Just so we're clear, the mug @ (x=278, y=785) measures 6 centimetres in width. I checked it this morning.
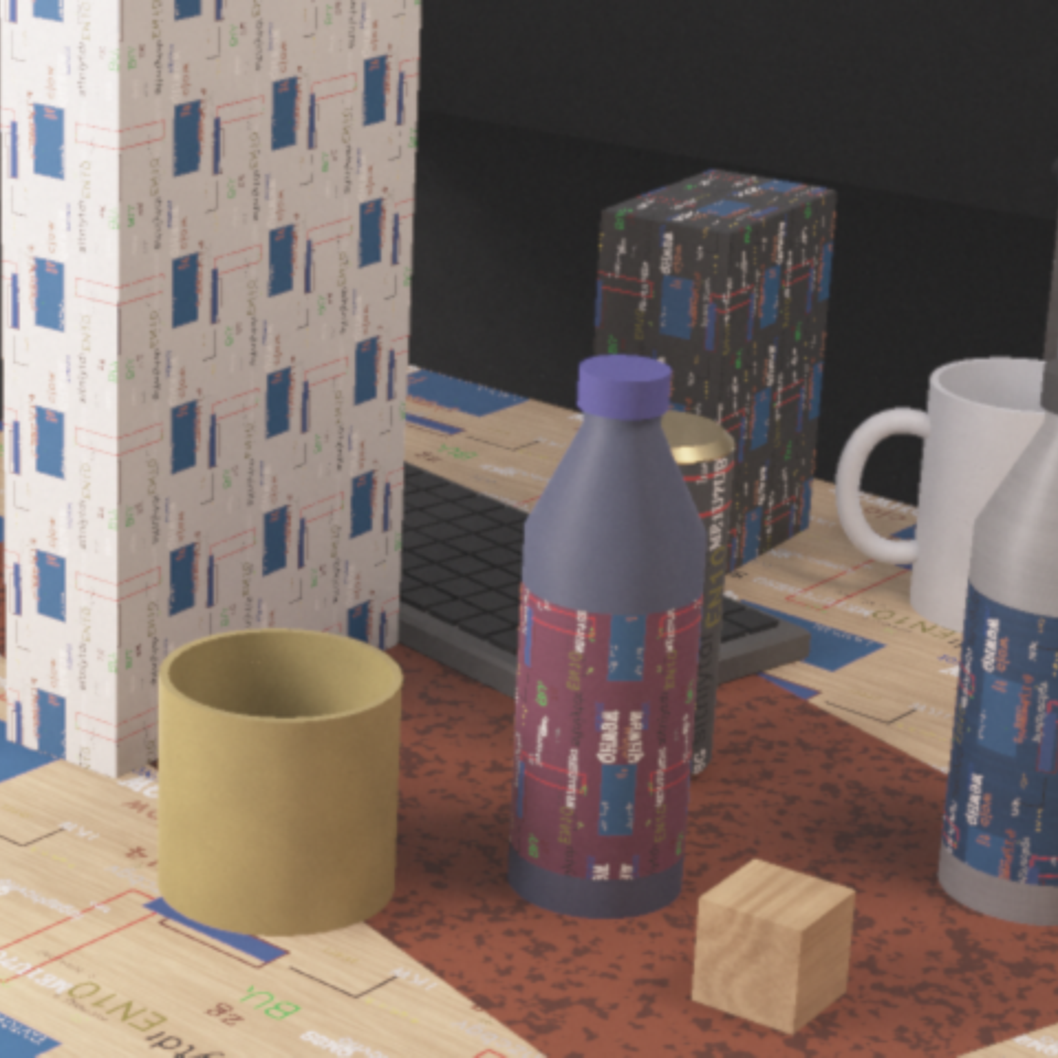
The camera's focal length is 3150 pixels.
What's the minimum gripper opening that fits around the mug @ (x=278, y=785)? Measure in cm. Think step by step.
Actual size = 6.0 cm (given)
So the width is 6.0 cm.
